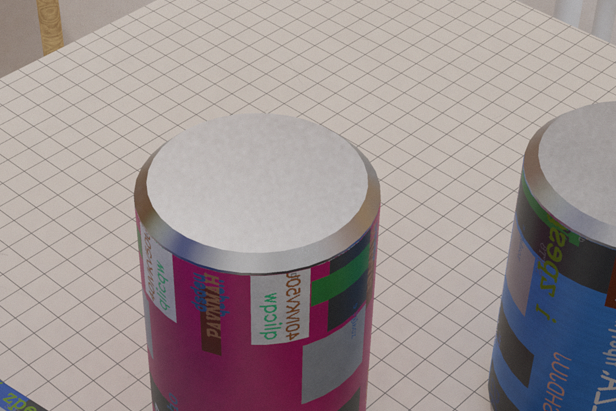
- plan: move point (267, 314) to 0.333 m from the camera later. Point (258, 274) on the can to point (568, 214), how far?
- 0.094 m
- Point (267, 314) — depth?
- 0.373 m
